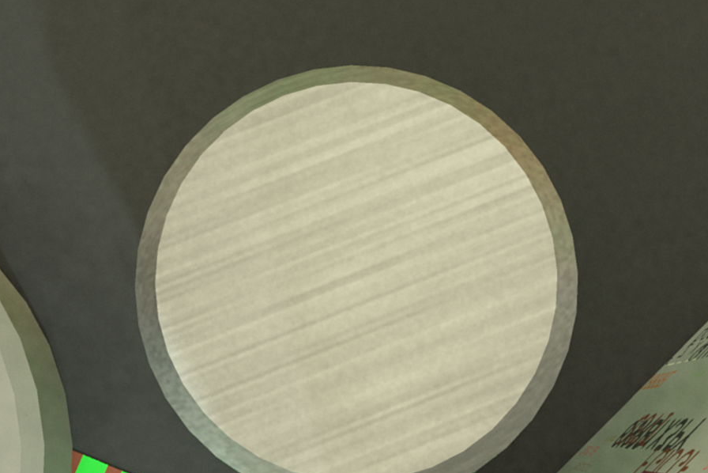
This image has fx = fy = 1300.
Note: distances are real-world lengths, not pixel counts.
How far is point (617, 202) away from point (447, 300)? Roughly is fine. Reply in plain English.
They're about 13 centimetres apart.
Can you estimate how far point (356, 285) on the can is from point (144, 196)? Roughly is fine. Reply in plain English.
I'd say 13 centimetres.
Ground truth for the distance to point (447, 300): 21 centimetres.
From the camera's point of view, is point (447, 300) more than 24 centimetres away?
no
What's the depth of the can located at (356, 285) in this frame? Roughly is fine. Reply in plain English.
21 centimetres from the camera.
